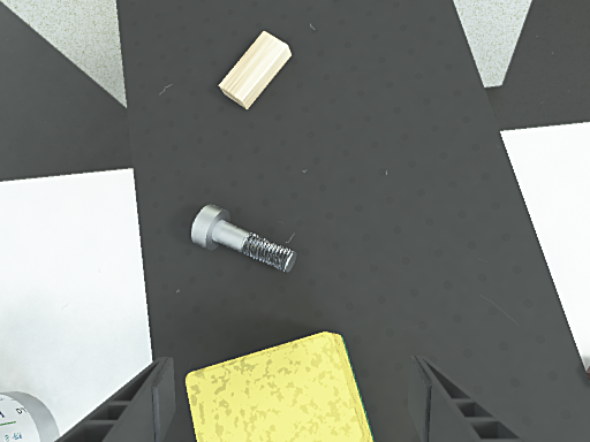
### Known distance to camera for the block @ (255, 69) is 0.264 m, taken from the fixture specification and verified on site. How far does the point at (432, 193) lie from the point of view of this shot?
0.236 m.

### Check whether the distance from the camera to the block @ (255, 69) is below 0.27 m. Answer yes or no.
Yes.

